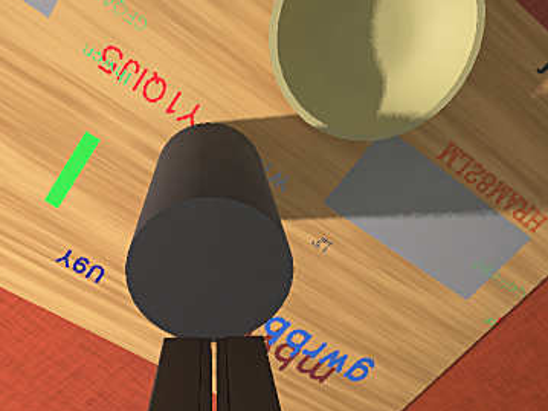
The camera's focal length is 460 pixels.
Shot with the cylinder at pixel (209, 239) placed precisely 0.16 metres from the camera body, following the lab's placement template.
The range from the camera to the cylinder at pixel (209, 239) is 0.16 metres.
